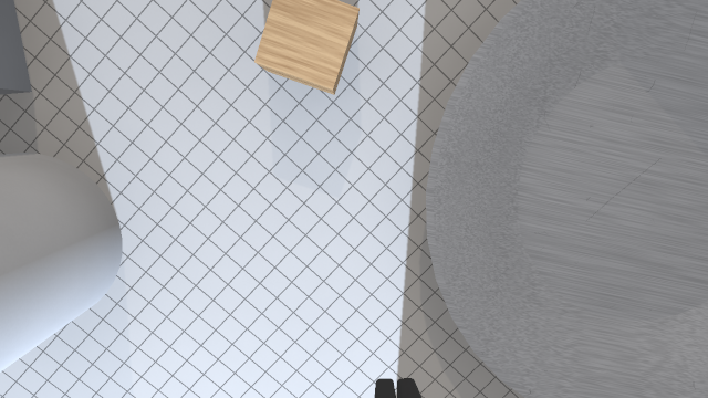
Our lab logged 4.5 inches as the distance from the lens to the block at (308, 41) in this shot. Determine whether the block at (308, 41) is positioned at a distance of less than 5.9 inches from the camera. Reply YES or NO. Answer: YES
